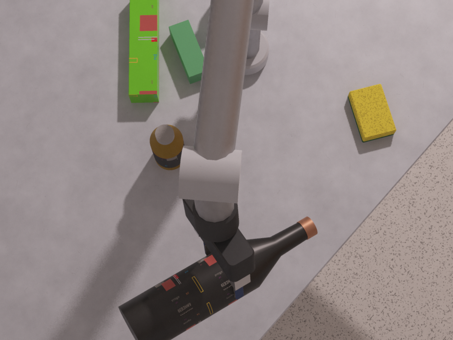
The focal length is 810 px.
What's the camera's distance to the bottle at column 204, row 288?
111 cm
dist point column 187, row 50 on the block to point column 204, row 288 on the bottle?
48.2 cm
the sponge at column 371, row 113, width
6.2 cm
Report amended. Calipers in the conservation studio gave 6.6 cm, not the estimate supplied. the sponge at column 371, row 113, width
6.6 cm
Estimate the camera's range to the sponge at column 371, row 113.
148.4 cm
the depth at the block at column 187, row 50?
150.8 cm
